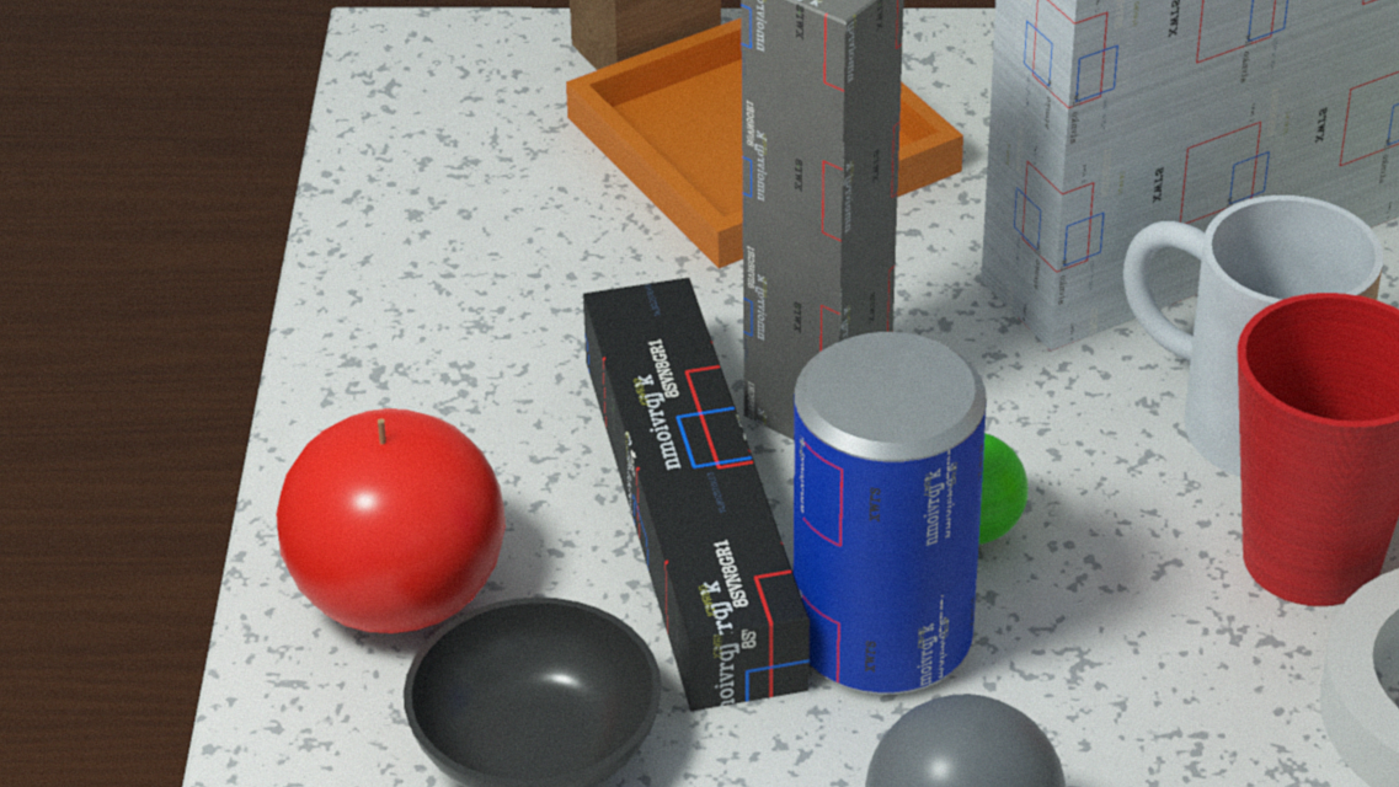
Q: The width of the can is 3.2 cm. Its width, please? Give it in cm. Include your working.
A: True size ≈ 3.2 cm, as given
No estimate is needed, so the answer is 3.2 cm.
